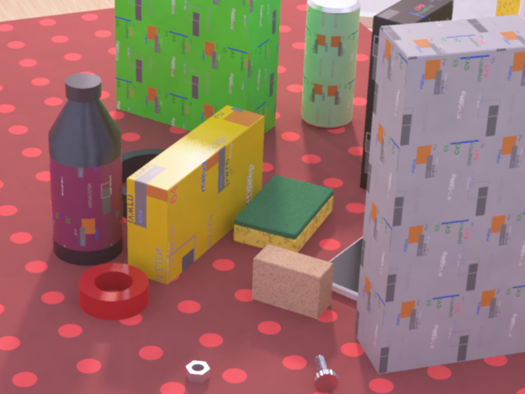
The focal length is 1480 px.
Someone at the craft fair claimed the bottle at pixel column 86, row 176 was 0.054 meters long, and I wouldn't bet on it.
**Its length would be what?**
approx. 0.169 meters

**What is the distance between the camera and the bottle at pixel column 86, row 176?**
approx. 1.232 meters

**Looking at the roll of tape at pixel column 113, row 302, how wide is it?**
approx. 0.057 meters

